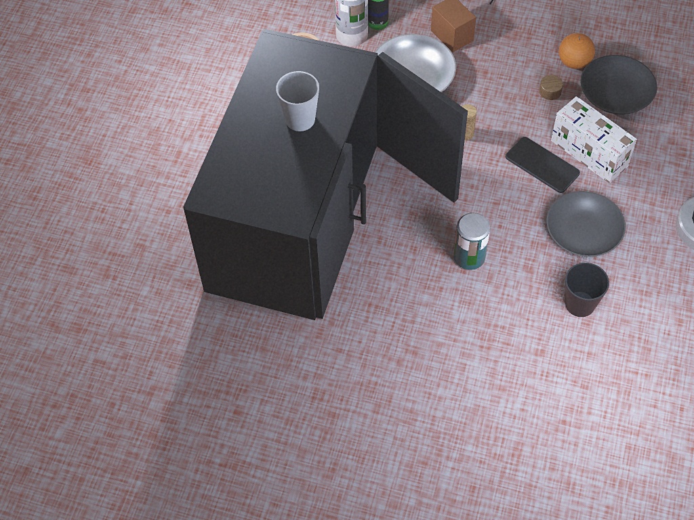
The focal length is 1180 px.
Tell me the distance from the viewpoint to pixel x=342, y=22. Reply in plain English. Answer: It's 2.7 metres away.
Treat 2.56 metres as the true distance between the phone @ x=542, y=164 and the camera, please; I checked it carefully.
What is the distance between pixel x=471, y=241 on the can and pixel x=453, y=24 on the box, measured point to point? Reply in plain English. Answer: I get 0.61 metres.
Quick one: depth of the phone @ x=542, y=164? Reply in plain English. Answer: Depth: 2.56 metres.
